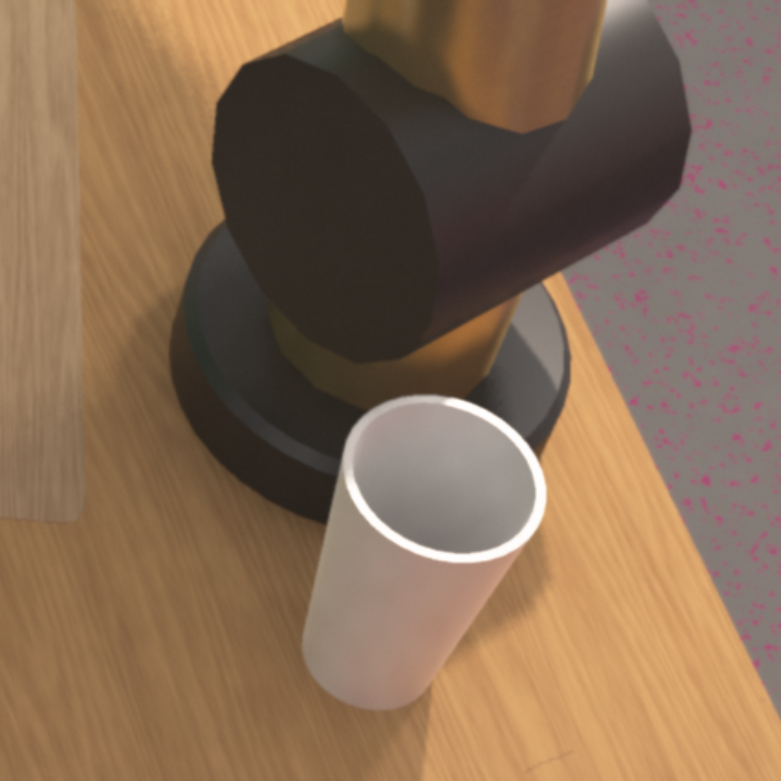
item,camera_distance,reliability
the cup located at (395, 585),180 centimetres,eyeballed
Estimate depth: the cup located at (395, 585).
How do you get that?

Physical size ≈ 6.0 cm
Edge pixels: (334, 501), (484, 604)
Size in pixels = √((484 − 334)² + (604 − 501)²) = 182 px
Focal length ≈ 3350 px
Depth = focal length × physical size / size in pixels = 3350 × 6.0 / 182 = 110.4 cm
